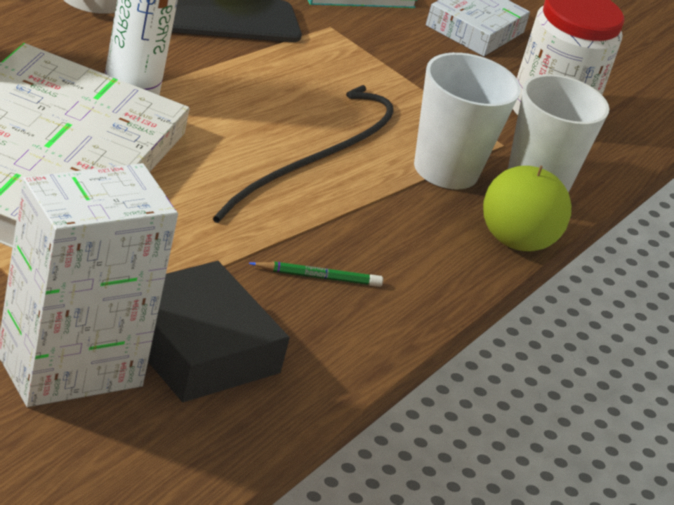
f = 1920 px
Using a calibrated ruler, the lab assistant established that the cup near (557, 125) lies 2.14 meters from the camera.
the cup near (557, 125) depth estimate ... 2.14 meters.
